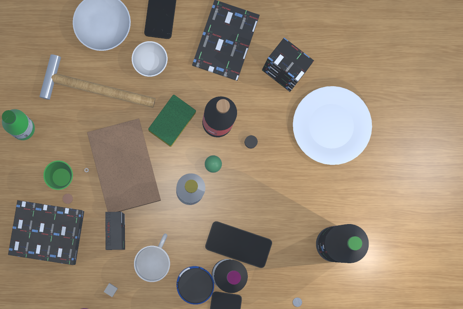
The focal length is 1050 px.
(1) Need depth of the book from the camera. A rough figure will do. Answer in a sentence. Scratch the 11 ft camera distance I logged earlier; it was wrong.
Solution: The depth is 9 ft.
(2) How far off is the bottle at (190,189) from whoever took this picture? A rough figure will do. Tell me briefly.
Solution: Somewhere near 8 ft.
